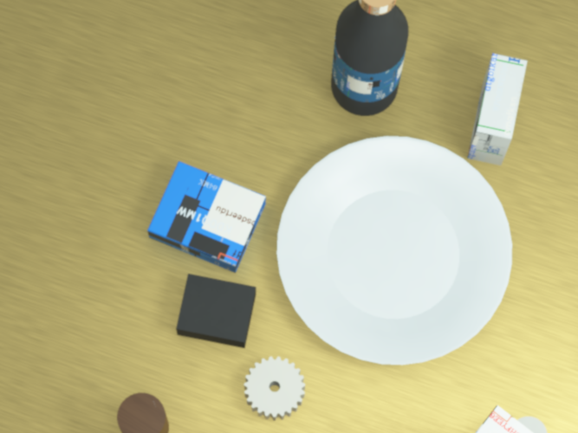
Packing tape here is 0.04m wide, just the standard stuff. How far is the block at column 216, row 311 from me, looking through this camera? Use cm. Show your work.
Physical size ≈ 6.0 cm
Edge pixels: (181, 303), (250, 317)
Apparent size = √((250 − 181)² + (317 − 303)²) = 70 px
Focal length ≈ 1970 px
Distance = focal length × physical size / apparent size = 1970 × 6.0 / 70 = 168.9 cm
